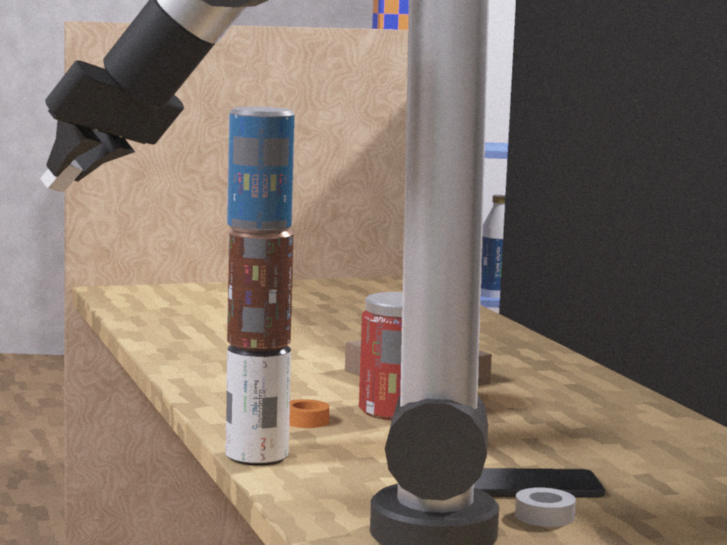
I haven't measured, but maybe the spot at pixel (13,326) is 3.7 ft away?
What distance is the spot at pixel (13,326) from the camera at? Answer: About 15.9 ft.
